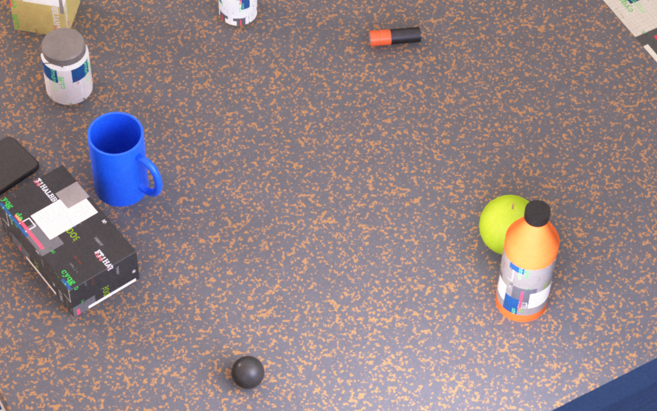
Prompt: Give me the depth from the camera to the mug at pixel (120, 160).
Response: 231 centimeters.

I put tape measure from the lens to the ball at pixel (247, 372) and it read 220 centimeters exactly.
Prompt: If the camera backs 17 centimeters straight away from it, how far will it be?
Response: 237 centimeters.

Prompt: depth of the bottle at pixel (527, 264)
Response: 219 centimeters.

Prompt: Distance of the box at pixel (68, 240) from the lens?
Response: 228 centimeters.

